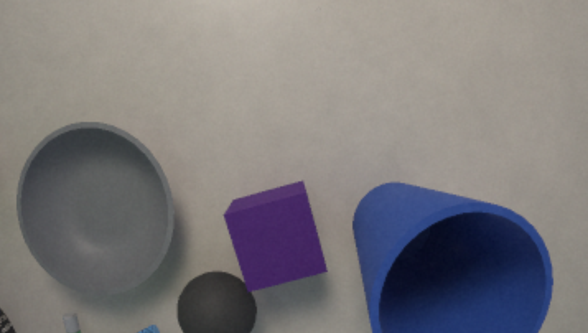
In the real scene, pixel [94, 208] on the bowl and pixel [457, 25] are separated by 22.7 cm, point to point.
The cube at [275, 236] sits 21 cm from the camera.
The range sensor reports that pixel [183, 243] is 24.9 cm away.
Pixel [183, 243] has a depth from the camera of 24.9 cm.
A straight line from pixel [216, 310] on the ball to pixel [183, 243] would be 5.2 cm long.
